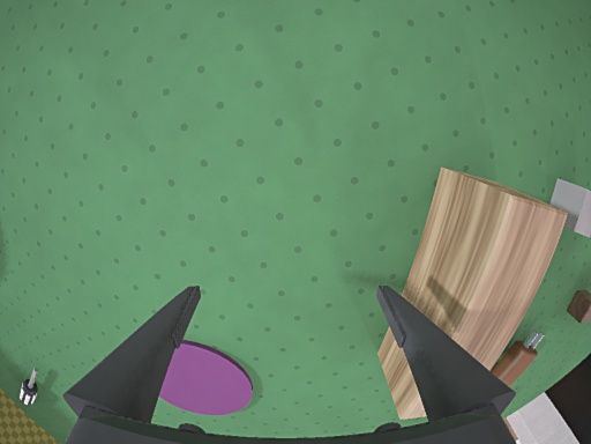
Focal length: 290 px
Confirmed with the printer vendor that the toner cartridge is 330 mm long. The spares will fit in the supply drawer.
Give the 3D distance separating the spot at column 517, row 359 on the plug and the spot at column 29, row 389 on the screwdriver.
506 mm.
